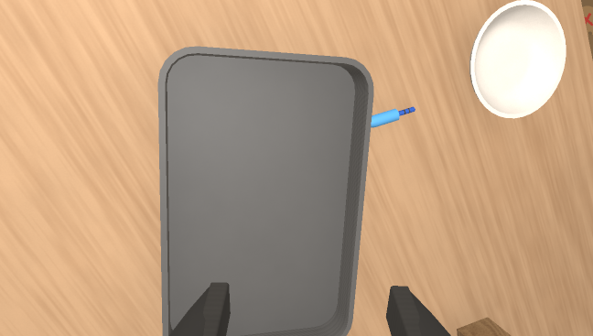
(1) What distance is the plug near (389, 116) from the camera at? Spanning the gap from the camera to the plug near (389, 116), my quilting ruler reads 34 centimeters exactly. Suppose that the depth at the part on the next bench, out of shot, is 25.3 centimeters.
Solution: 34 centimeters
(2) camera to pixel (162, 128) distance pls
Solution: 27.3 centimeters
